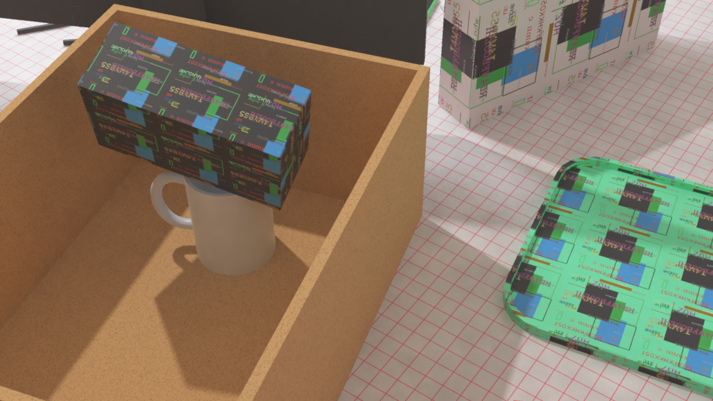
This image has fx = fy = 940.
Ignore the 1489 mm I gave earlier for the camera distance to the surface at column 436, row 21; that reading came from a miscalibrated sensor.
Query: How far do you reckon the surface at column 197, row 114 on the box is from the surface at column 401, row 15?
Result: I'd say 291 mm.
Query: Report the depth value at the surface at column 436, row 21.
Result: It's roughly 1143 mm from the lens.
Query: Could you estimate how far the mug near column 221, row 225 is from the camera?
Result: It's roughly 791 mm from the lens.
